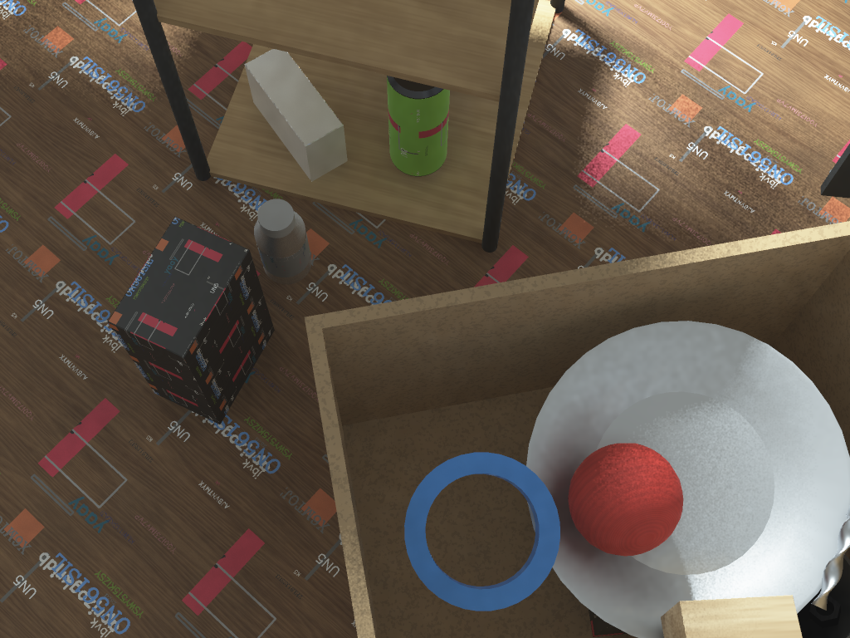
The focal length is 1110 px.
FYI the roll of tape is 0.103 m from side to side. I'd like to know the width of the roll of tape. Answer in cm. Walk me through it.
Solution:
Actual span ≈ 10.3 cm, as given
There's nothing to calculate: the width is 10.3 cm.
